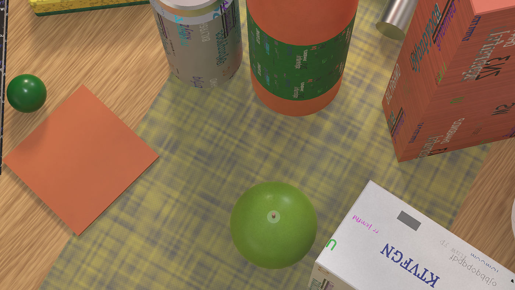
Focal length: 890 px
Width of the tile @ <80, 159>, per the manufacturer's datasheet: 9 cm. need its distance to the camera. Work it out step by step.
Real size ≈ 9.0 cm (as stated)
Edges: (40, 198), (120, 119)
Apparent size = √((120 − 40)² + (198 − 119)²) = 112 px
Depth = focal length × real size ÷ apparent size = 890 × 9.0 ÷ 112 = 71.5 cm
